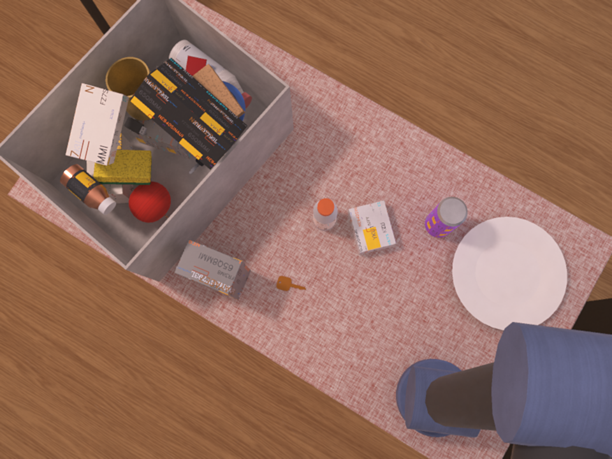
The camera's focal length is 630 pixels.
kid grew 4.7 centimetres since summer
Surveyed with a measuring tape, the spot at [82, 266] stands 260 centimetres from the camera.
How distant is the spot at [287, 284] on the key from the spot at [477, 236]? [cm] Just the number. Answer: 52.2
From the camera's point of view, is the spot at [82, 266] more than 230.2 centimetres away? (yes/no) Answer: Yes.
